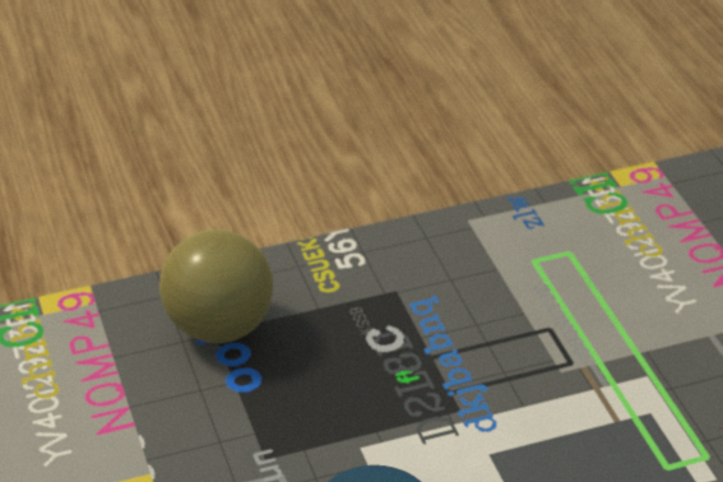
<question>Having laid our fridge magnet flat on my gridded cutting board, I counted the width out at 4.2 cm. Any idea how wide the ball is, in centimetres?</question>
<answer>4.2</answer>
